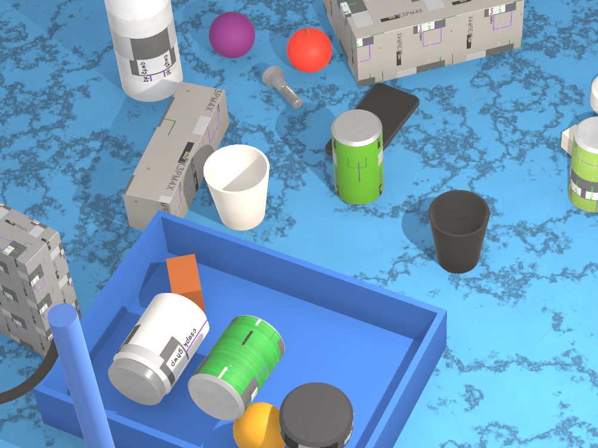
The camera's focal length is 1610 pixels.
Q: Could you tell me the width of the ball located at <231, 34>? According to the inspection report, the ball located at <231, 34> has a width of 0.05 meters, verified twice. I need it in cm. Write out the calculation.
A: Real size = 5.0 cm (as stated)
No estimate is needed, so the answer is 5.0 cm.
